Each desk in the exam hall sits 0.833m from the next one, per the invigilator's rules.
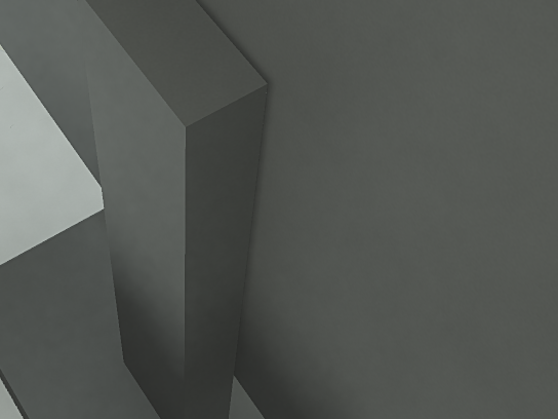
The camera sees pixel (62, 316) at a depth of 0.509m.
